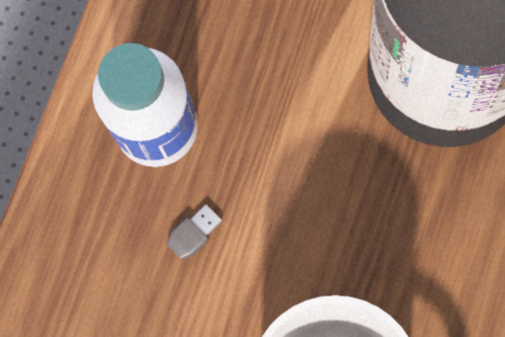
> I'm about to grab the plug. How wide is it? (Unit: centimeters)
1.7 cm
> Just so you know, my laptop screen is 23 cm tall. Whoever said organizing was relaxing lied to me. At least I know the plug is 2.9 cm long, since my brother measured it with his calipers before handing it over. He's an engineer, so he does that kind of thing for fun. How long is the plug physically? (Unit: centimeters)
2.9 cm
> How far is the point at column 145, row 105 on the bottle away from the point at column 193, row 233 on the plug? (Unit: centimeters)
9.9 cm
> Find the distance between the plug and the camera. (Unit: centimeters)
69.1 cm
